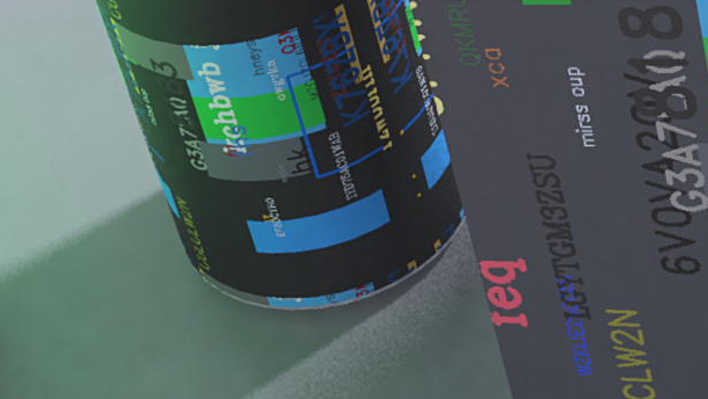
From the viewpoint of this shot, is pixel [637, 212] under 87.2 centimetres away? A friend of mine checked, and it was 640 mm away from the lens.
yes
